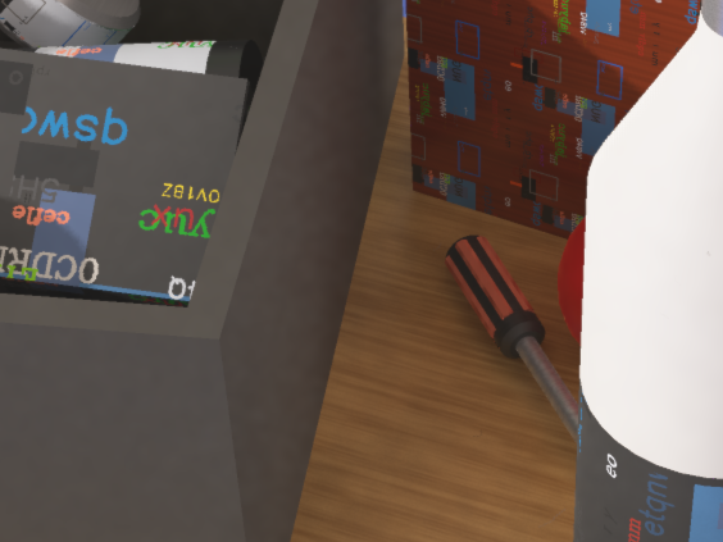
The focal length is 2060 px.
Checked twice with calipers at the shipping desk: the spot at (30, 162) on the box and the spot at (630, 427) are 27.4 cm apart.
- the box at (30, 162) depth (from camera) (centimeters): 78
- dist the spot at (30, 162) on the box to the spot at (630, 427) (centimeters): 27.4
